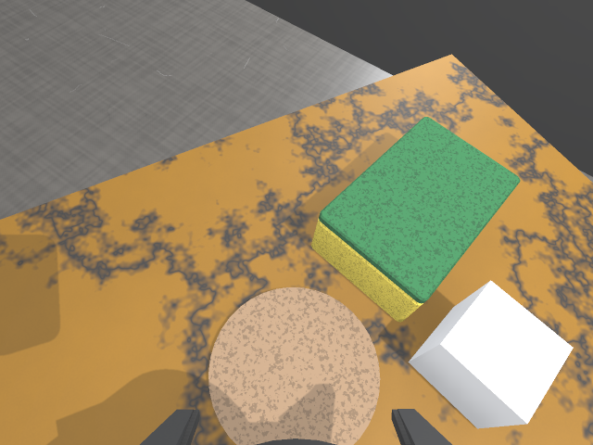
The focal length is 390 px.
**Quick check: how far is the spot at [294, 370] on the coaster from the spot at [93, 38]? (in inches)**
12 inches

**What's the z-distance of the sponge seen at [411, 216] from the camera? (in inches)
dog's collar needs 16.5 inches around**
8.4 inches

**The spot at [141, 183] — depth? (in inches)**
10.1 inches

